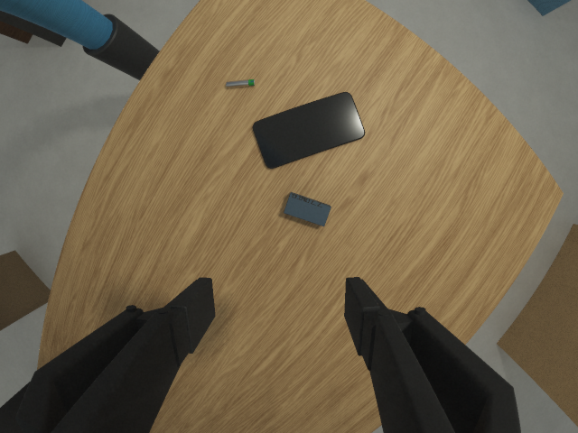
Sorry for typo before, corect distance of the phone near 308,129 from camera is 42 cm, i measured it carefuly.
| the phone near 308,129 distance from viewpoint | 42 cm. |
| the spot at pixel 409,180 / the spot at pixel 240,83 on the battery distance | 30.6 cm. |
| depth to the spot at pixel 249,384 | 50.6 cm. |
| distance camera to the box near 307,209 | 42.2 cm. |
